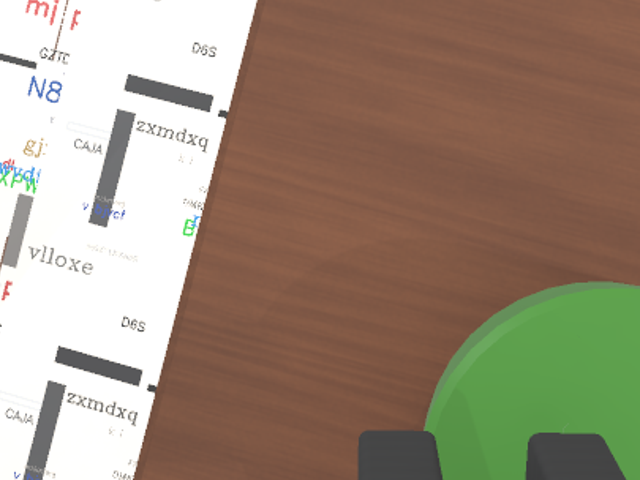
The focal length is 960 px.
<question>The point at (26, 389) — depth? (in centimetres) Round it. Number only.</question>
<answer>86</answer>
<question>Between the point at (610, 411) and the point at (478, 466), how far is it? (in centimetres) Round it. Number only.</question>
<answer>2</answer>
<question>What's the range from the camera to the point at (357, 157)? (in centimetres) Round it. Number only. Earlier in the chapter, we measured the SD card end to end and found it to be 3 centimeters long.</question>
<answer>16</answer>
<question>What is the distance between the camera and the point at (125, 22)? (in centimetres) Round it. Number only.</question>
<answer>85</answer>
